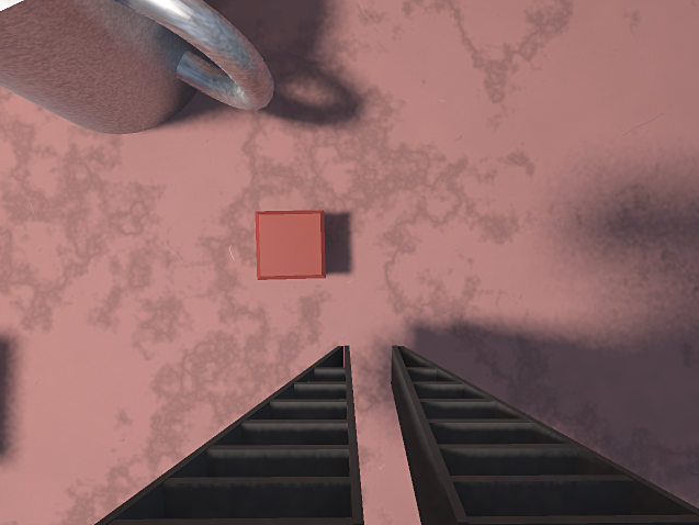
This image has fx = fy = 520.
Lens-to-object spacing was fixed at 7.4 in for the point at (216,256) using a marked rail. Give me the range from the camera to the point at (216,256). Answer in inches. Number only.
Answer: 7.4
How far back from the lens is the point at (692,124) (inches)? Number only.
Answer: 7.8
